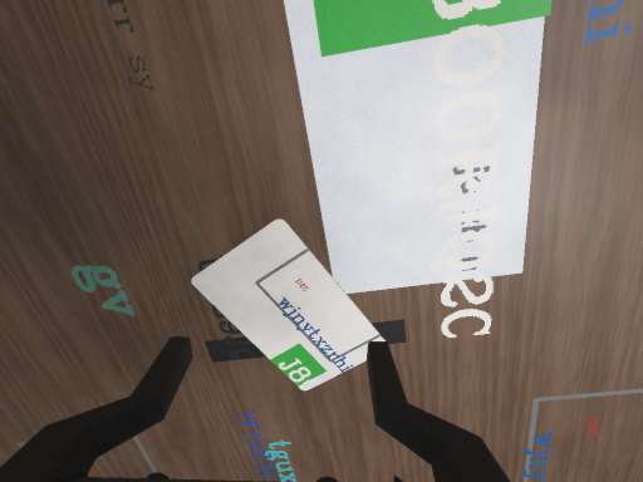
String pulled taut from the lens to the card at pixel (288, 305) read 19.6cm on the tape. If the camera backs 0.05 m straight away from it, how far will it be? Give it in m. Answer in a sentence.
That comes to 0.246 m.
